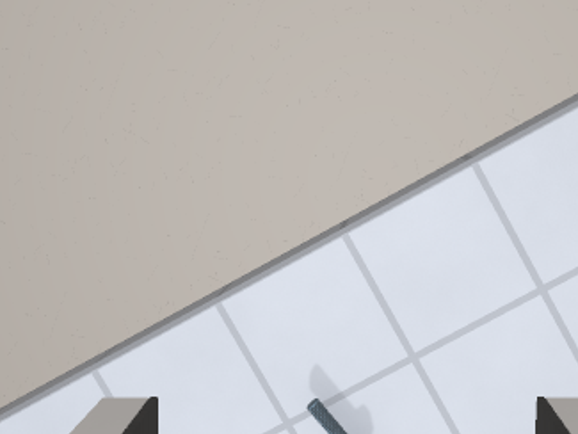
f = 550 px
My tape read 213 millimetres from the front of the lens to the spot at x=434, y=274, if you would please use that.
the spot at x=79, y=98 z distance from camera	936 millimetres
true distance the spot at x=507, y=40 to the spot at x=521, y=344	724 millimetres
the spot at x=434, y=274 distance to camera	213 millimetres
